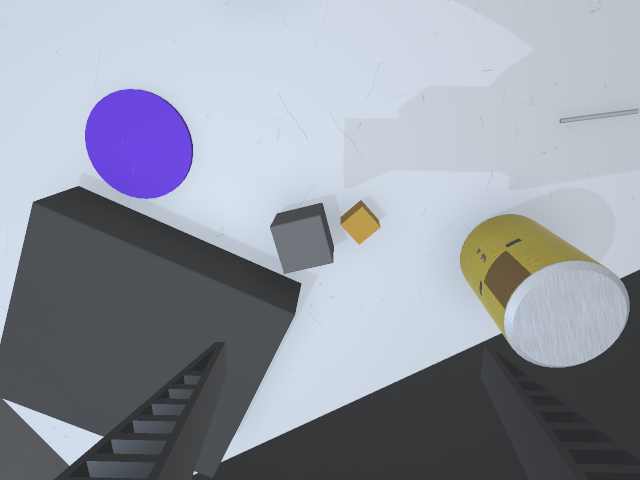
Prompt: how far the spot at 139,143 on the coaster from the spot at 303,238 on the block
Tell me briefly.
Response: Estimated: 15.4 centimetres.

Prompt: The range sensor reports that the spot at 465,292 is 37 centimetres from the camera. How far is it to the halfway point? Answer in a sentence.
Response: Going by the figure you gave, it's 18.5 centimetres.

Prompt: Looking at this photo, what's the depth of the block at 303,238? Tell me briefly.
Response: 31.8 centimetres.

